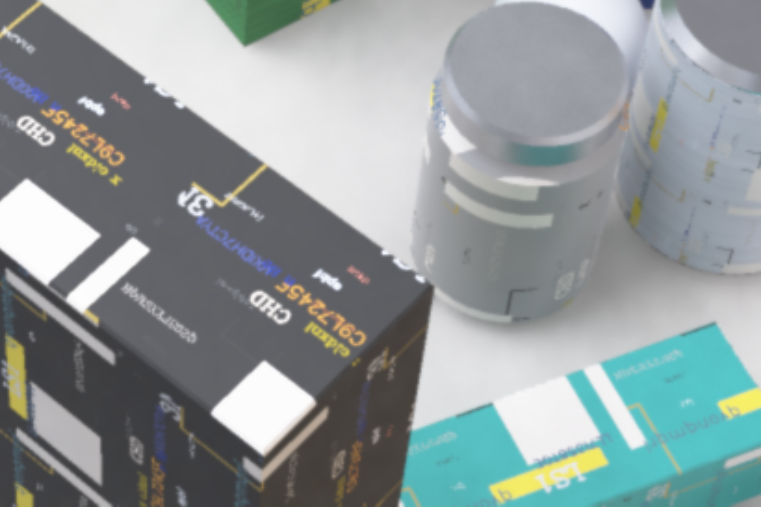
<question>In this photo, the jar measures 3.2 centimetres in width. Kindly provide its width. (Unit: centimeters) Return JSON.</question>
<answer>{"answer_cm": 3.2}</answer>
